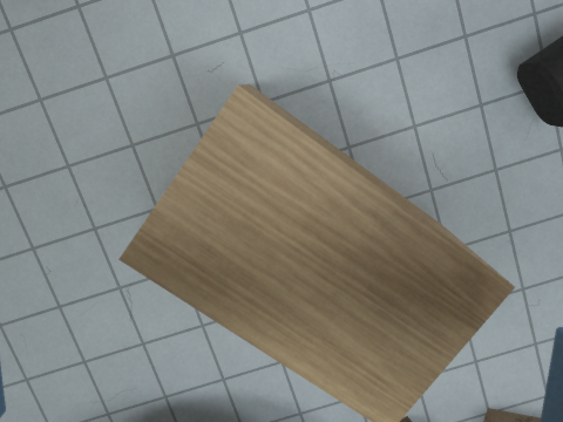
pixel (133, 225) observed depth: 19.5 centimeters
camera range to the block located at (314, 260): 13.4 centimeters
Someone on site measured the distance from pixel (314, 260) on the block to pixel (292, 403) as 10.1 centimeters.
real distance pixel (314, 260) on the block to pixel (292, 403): 10.1 centimeters
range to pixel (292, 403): 21.1 centimeters
